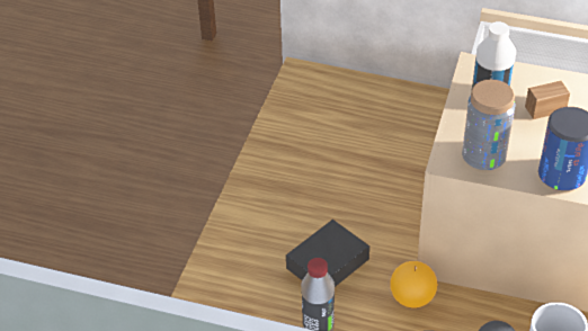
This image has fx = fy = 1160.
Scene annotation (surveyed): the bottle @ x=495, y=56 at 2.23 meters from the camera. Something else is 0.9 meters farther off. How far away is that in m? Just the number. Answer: 3.13
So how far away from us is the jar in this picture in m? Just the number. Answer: 2.12
